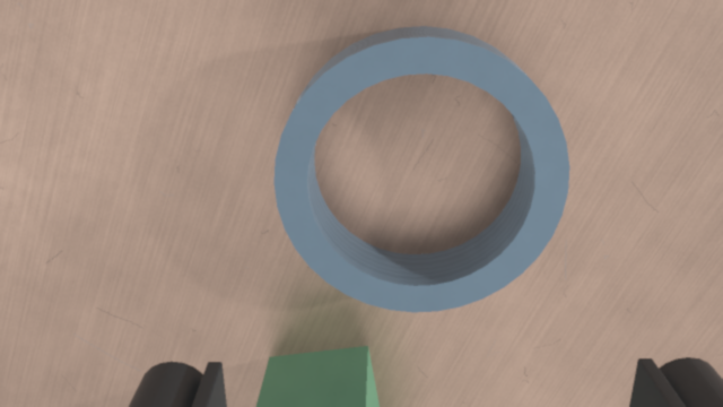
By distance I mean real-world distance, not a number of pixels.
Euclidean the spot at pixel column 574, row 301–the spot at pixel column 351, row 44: 13 centimetres
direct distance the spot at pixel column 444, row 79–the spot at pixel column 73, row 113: 13 centimetres
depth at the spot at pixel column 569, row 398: 28 centimetres
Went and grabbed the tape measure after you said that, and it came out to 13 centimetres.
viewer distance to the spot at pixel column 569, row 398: 13 centimetres
